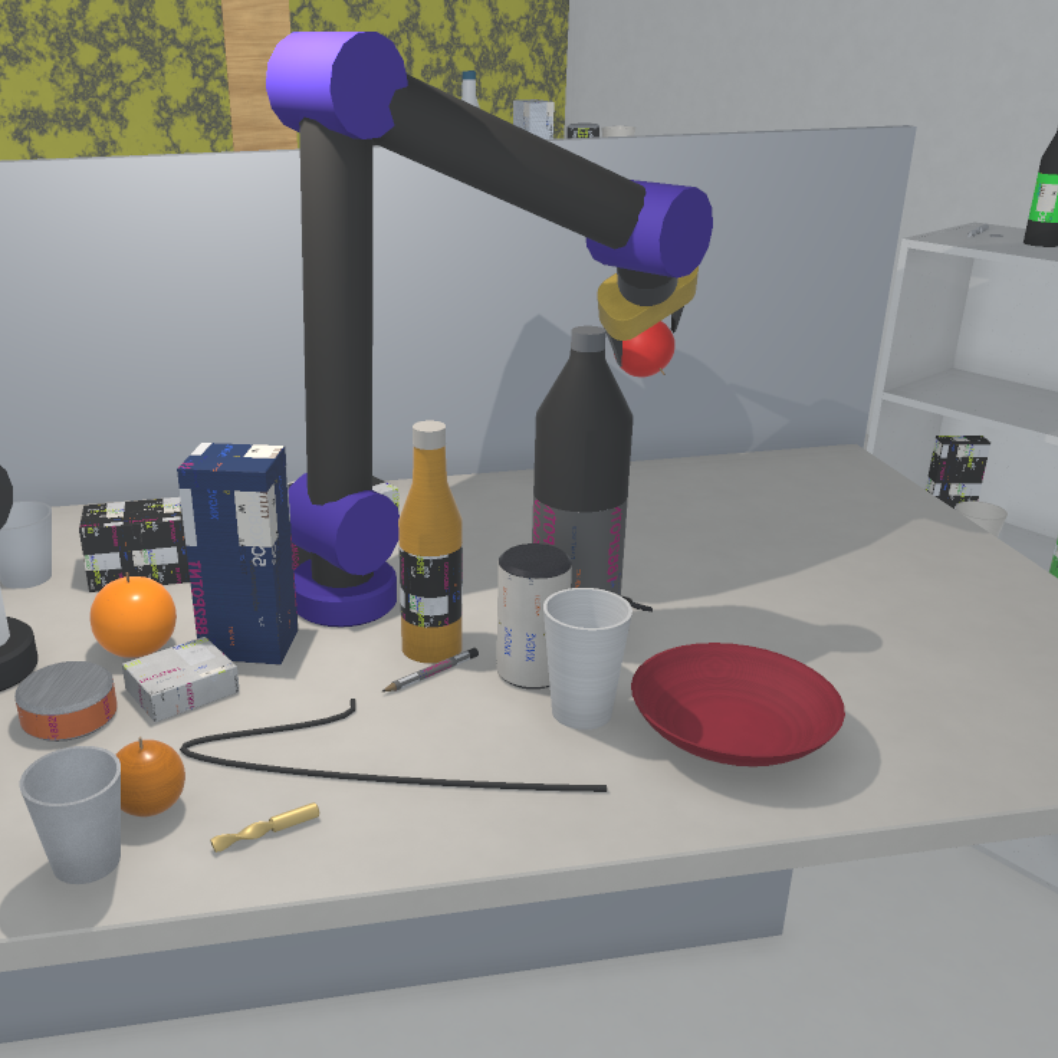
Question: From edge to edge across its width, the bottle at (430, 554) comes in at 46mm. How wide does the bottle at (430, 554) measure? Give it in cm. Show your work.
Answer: Physical size ≈ 4.6 cm (given)
Answer: 4.6 cm
